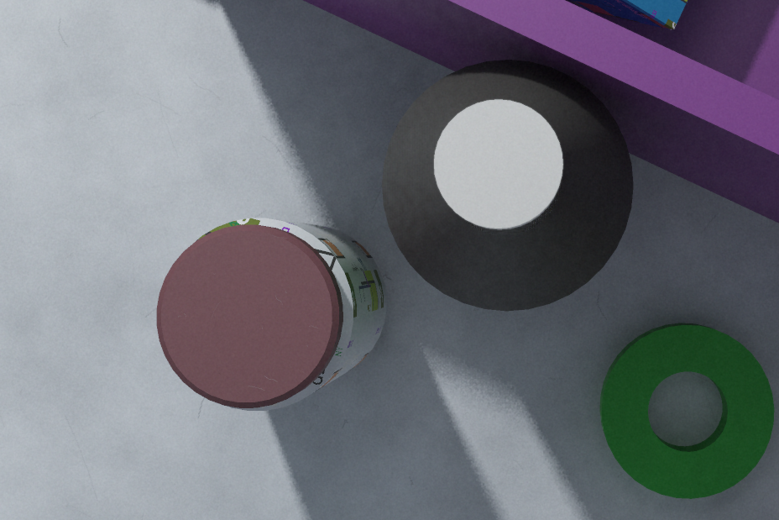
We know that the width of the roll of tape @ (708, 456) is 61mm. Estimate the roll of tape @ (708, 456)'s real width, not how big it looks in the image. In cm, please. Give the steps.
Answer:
Real size: about 6.1 cm (from the question)
So the width is 6.1 cm.
